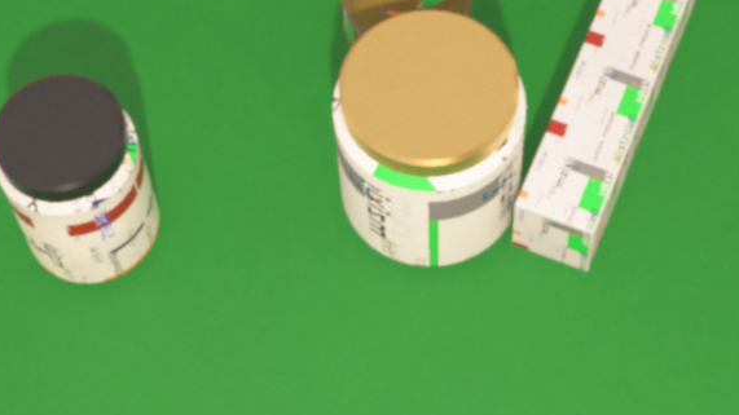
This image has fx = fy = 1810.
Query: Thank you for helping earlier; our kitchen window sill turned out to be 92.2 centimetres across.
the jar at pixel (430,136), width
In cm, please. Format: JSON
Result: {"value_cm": 8.5}
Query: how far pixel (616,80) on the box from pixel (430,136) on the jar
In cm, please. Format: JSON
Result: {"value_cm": 12.7}
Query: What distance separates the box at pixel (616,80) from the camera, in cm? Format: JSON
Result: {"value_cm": 88.2}
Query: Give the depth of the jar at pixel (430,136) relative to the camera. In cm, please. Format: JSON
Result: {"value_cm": 80.1}
